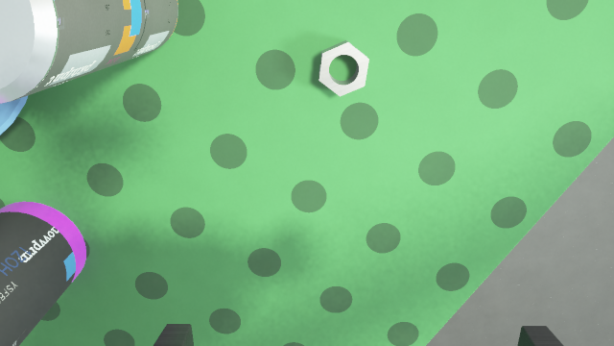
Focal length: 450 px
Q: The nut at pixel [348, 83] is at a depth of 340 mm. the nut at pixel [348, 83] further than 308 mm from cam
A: Yep.
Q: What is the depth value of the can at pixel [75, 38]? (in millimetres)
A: 189
